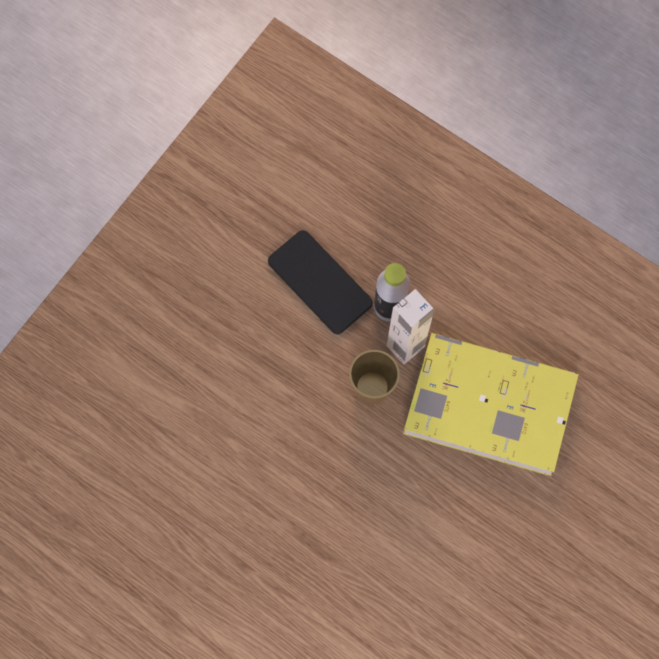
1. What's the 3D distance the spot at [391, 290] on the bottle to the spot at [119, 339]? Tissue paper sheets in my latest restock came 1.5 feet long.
1.4 feet
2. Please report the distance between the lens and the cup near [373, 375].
7.2 feet
